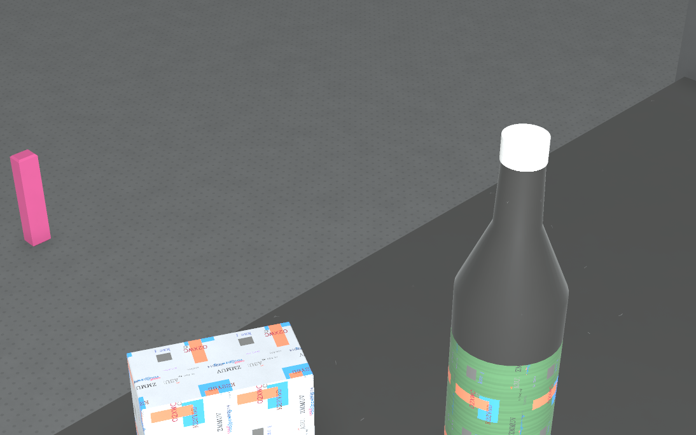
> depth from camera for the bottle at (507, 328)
about 29.6 inches
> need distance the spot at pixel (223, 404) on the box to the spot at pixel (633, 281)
about 17.5 inches
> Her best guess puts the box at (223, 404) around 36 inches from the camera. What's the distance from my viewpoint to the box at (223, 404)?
about 33.5 inches
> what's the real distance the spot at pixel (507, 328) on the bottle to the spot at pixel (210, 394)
about 9 inches
